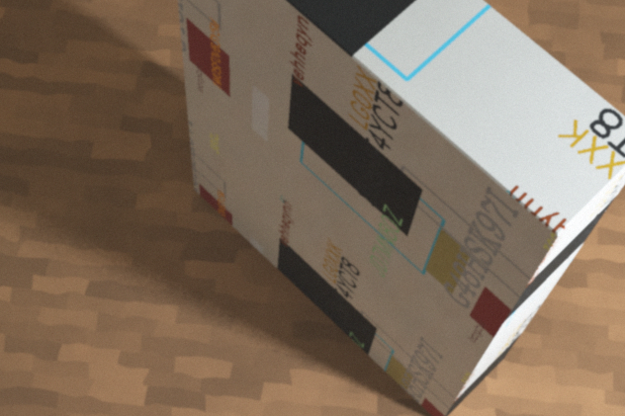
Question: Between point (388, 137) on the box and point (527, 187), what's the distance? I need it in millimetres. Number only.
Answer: 70

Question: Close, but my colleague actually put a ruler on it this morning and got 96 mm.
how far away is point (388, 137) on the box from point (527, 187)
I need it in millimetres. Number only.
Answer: 96

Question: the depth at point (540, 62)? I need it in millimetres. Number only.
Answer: 669

